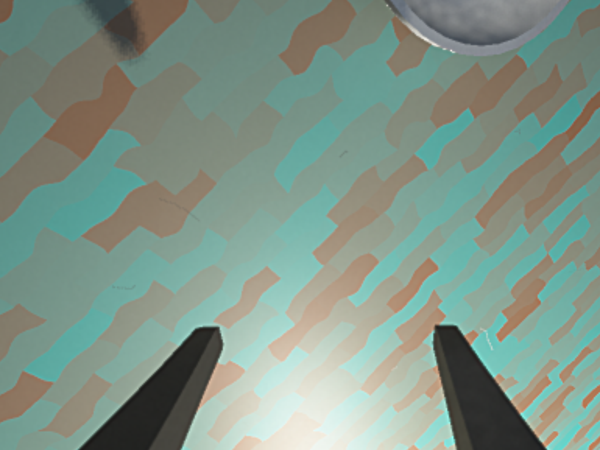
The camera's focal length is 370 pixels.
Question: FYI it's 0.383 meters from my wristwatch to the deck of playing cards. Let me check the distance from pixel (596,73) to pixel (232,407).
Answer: About 0.227 meters apart.

